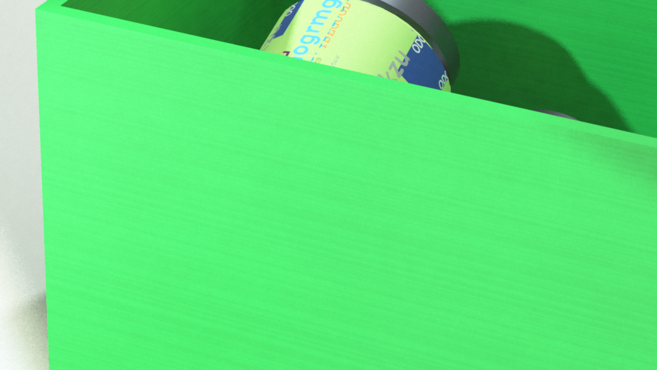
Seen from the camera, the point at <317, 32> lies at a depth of 0.87 m.
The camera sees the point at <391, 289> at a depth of 0.78 m.
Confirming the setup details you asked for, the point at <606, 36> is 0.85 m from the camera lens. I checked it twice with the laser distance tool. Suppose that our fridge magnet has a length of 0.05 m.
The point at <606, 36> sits 0.85 m from the camera.
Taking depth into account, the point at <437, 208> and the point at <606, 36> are 0.18 m apart.
